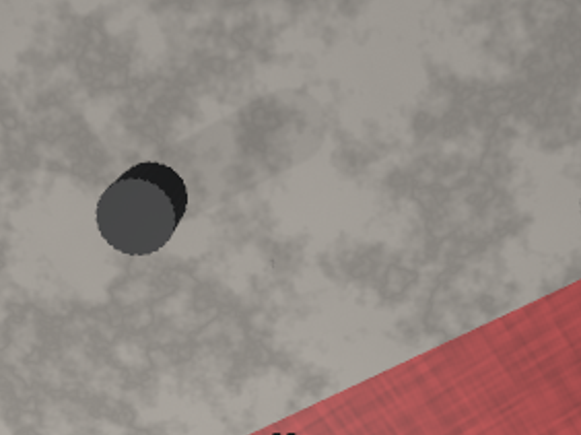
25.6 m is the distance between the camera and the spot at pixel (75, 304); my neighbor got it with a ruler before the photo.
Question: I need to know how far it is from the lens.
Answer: That 25.6 m doesn't fit this picture. I'd estimate 25.6 cm.

